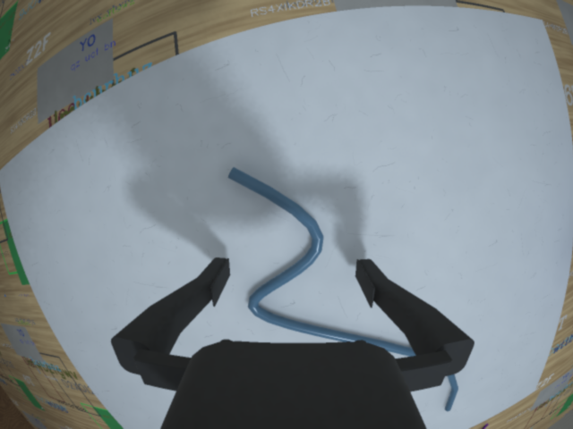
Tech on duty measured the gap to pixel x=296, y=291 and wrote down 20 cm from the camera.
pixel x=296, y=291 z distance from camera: 20 cm.
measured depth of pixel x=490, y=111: 16 cm.
